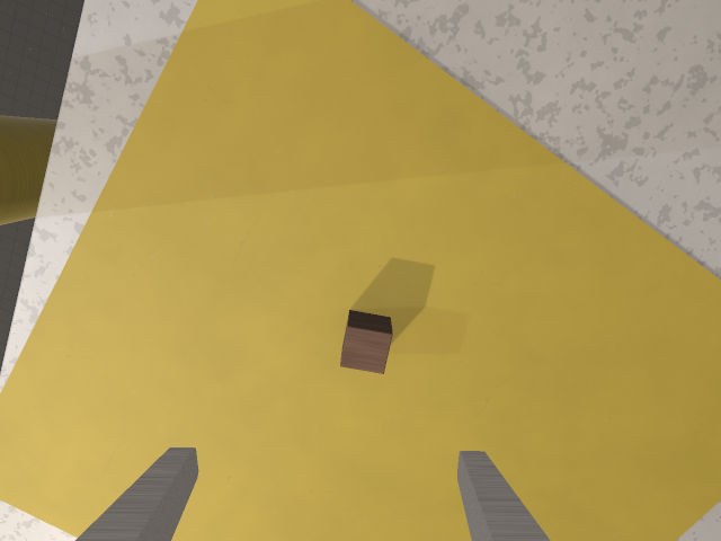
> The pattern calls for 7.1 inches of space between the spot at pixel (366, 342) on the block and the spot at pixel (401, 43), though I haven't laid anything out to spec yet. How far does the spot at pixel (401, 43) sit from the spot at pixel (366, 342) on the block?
approx 6.6 inches
